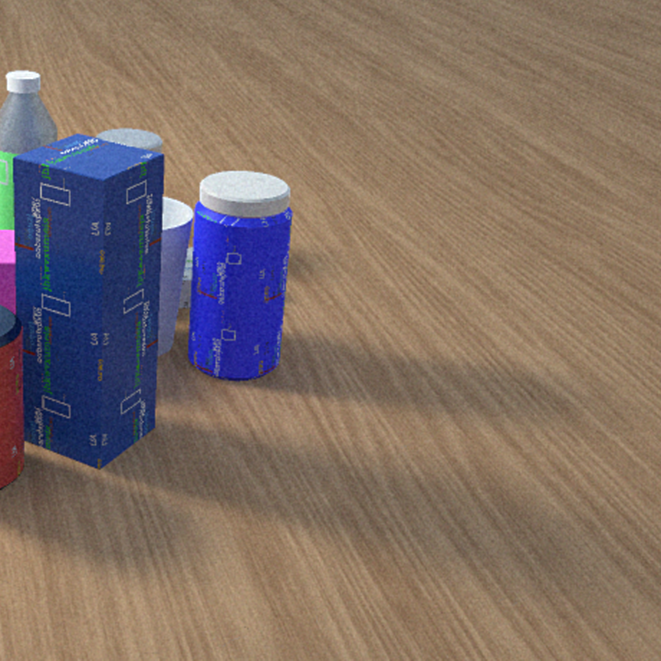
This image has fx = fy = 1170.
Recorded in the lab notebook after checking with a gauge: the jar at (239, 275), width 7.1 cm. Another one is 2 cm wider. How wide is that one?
9.1 cm
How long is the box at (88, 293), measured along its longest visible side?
21.8 cm
